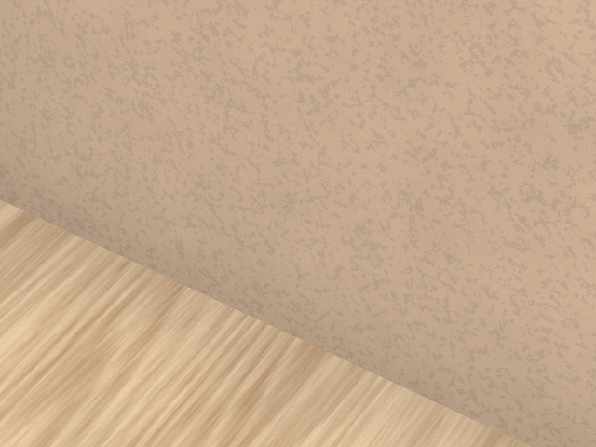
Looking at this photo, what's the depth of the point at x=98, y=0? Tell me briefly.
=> Looks like 44.3 cm.
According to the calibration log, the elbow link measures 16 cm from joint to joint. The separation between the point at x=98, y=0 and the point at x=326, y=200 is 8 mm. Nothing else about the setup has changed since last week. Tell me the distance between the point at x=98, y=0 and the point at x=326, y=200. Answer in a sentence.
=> That 8 mm doesn't fit this picture. I'd estimate 8 cm.
